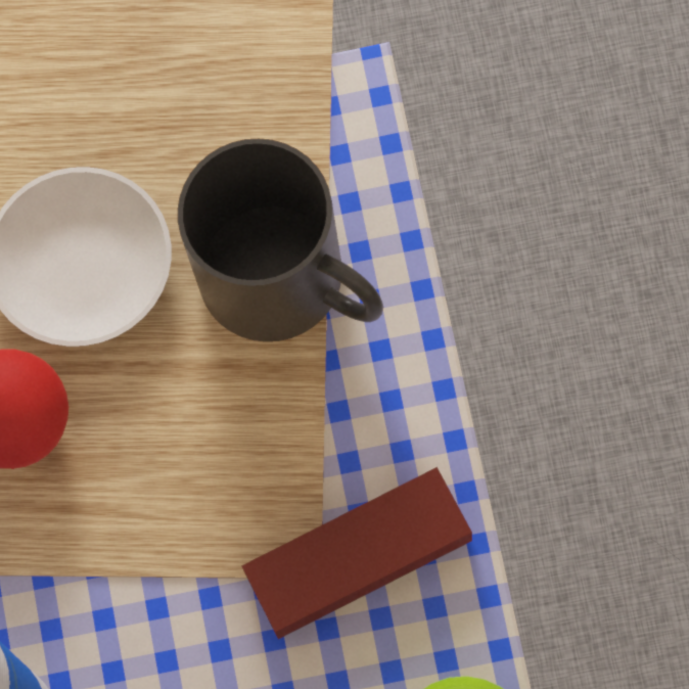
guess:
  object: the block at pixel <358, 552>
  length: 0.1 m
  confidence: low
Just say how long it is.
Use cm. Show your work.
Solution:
Distance from the camera: about 132.3 cm
Opposite edges: (260, 602), (456, 503)
Apparent size = sqrt((456 - 260)^2 + (602 - 503)^2) = 220 px
Focal length: about 2440 px
Real size = distance from the camera * apparent size / focal length = 132.3 * 220 / 2440 = 11.9 cm
